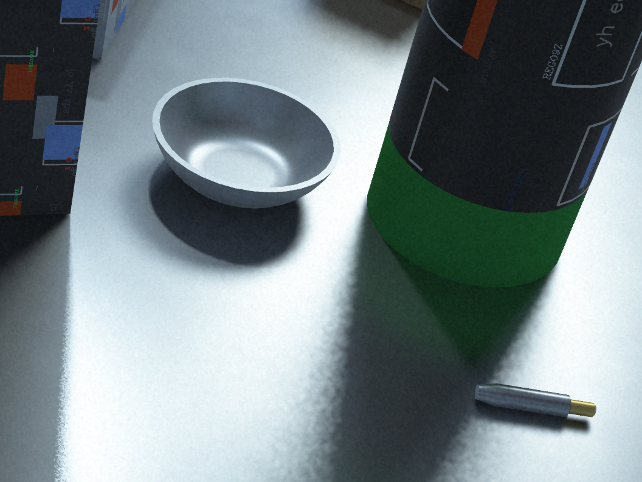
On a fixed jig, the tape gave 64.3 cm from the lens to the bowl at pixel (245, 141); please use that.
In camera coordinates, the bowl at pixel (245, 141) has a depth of 64.3 cm.
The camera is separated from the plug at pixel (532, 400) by 55 cm.
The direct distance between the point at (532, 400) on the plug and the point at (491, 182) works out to 8.7 cm.
